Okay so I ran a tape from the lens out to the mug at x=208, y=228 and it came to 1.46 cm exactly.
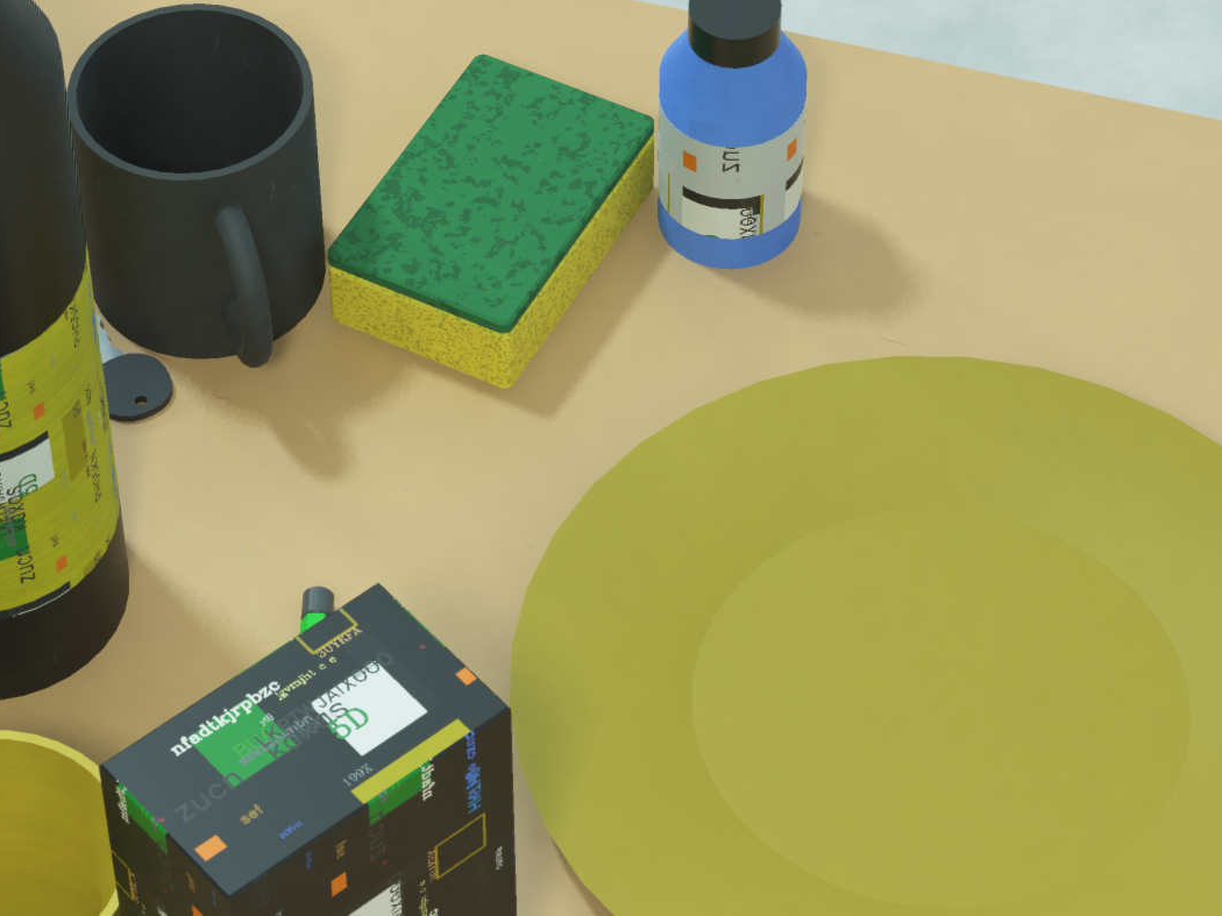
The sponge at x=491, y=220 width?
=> 0.07m
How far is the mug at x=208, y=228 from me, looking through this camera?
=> Roughly 1.46m. The 1.46 cm figure must have the wrong number or unit.
